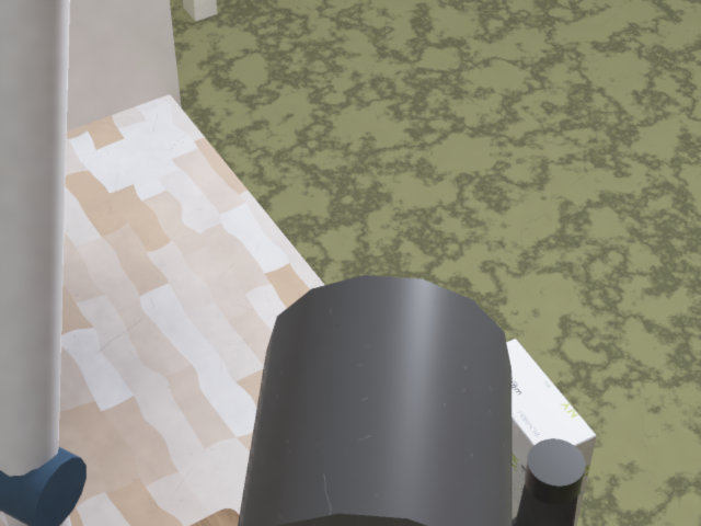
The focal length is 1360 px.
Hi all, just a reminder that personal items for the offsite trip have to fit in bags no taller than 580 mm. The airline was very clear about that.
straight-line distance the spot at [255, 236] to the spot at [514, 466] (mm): 433
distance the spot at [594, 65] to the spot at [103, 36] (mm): 1735
